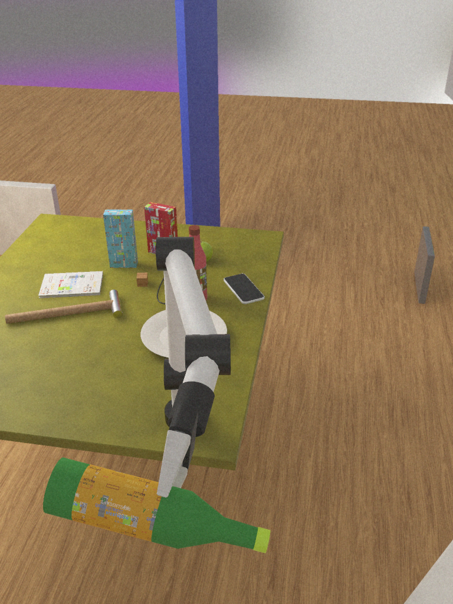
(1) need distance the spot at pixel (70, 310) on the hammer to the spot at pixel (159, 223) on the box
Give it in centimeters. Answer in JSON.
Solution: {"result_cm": 41.8}
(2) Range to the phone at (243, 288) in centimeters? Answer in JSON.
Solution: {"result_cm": 186.7}
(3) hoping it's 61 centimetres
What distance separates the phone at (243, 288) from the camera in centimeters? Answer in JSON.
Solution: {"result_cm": 186.7}
